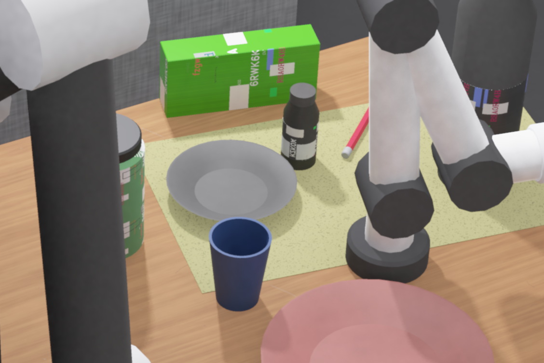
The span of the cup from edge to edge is 0.2 feet.
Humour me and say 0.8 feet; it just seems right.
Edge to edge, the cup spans 0.2 feet.
